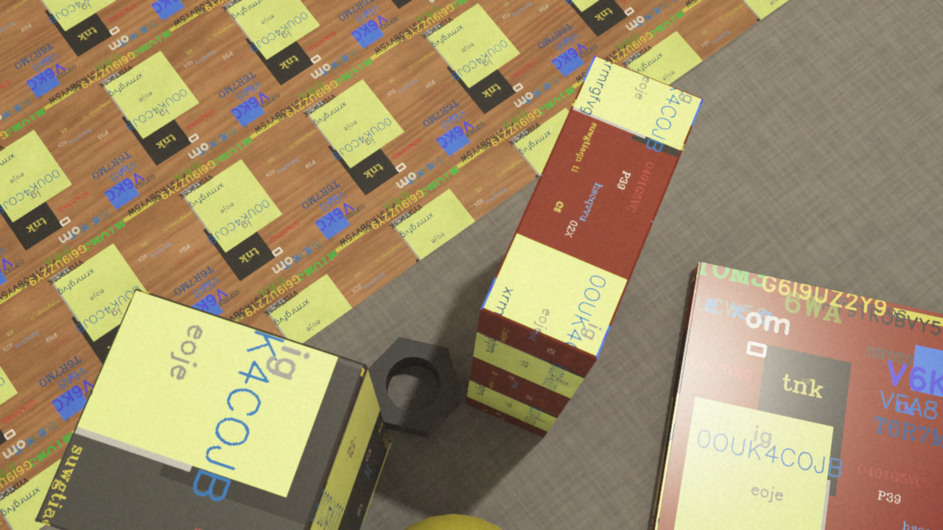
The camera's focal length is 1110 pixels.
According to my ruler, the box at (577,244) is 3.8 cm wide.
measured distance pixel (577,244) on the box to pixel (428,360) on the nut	16.3 cm.
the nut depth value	49.4 cm.
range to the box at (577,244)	34.7 cm.
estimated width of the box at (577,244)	3.8 cm.
